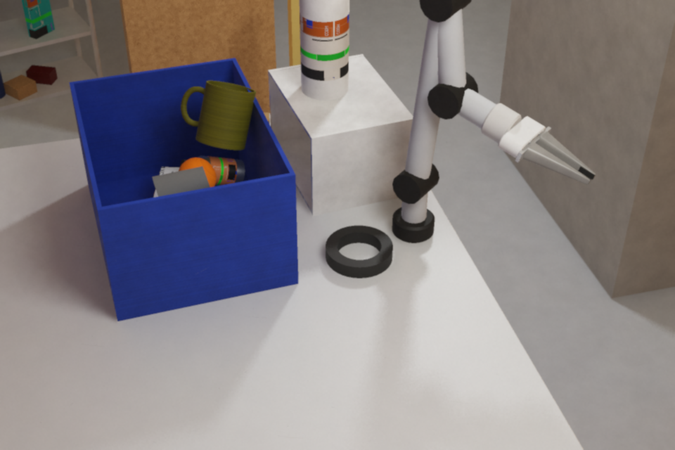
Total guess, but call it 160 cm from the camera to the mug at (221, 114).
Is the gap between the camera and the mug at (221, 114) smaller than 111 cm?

No

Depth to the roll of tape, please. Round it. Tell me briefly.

Around 164 cm.

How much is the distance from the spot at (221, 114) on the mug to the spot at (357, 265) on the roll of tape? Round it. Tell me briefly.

~34 cm

